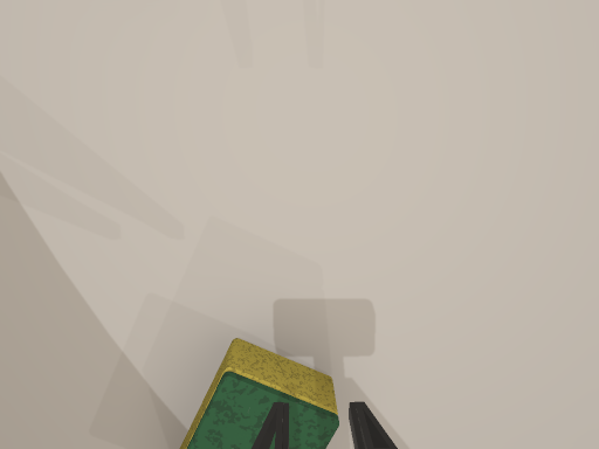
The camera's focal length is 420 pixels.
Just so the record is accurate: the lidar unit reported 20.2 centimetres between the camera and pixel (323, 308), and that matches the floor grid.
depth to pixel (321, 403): 18.4 centimetres
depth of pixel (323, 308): 20.2 centimetres
